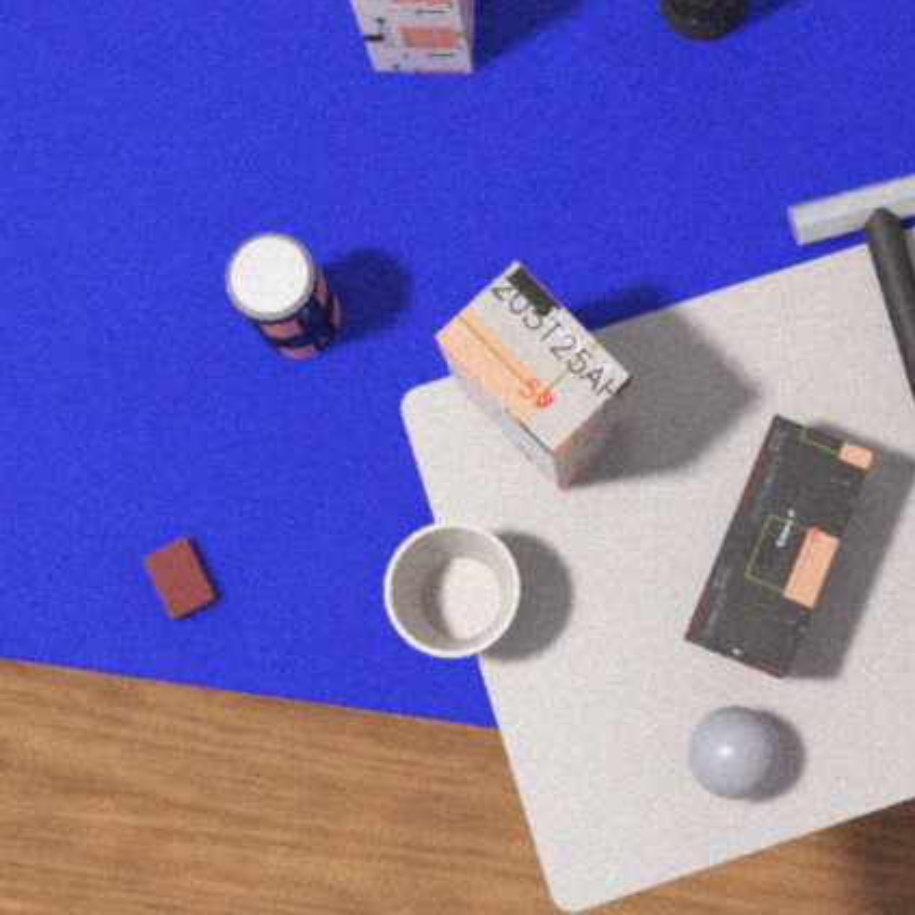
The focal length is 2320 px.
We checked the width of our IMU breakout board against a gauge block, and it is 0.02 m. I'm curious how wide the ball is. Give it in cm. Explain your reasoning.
Distance ~ 140.1 cm
Endpoints: (688, 752), (779, 752)
Size in pixels = 779 - 688 = 91 px
Actual size = distance * size in pixels / focal length = 140.1 * 91 / 2320 = 5.5 cm
